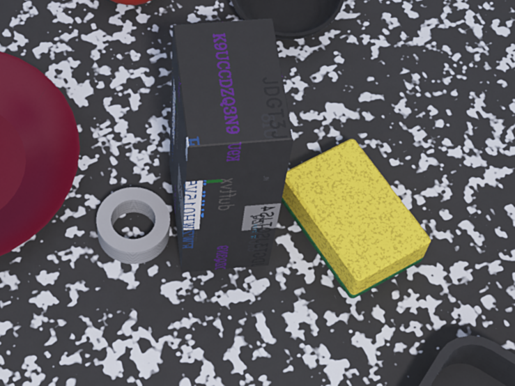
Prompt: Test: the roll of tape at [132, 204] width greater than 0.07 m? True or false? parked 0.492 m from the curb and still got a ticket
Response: false

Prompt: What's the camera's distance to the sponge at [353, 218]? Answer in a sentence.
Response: The depth is 0.809 m.

